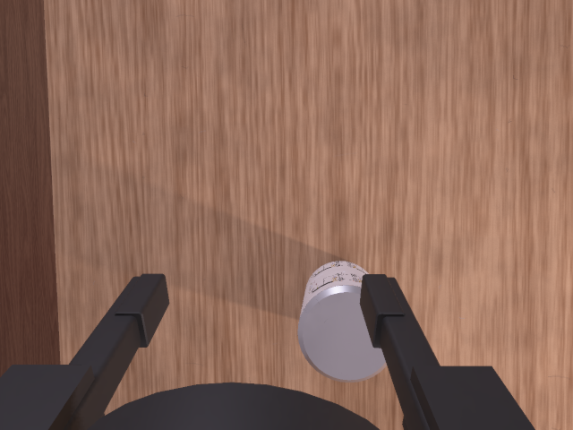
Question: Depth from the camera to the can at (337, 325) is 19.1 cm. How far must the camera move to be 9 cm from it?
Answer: 10.1 cm

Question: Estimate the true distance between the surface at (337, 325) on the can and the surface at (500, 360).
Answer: 15.5 cm

